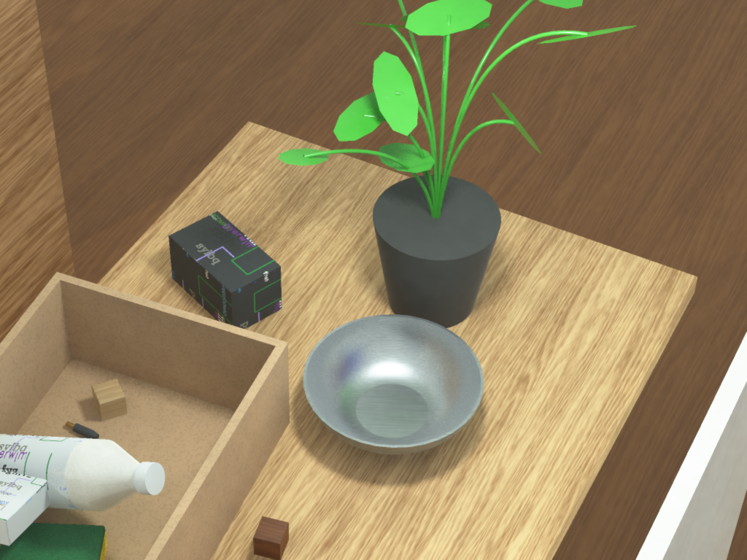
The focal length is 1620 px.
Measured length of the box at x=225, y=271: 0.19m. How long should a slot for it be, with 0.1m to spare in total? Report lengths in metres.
0.29
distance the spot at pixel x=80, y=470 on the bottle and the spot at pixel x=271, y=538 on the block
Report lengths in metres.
0.27
